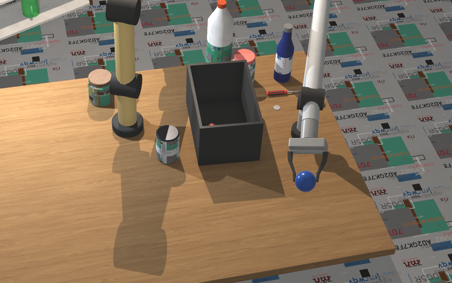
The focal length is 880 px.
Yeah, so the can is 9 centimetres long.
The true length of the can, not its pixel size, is 9 centimetres.
